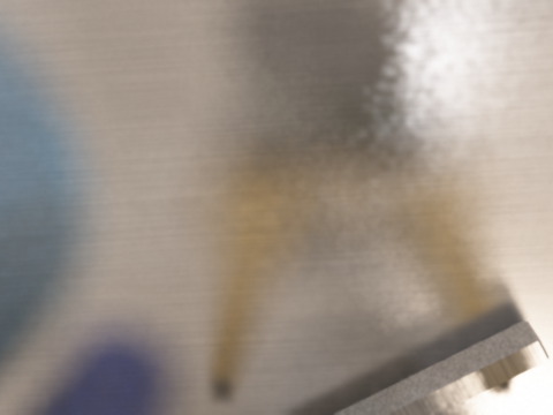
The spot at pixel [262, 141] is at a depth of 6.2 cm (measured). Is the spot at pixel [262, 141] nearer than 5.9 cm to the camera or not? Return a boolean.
false
